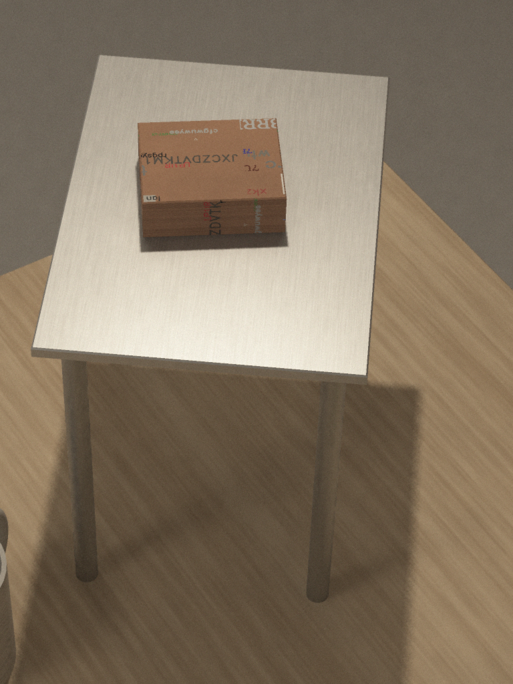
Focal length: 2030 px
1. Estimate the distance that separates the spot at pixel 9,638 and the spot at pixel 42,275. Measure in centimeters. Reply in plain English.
The vector from the spot at pixel 9,638 to the spot at pixel 42,275 has a length of 35 centimeters.
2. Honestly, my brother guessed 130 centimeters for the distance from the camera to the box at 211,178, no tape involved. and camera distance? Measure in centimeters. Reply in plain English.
The box at 211,178 has a depth from the camera of 120 centimeters.
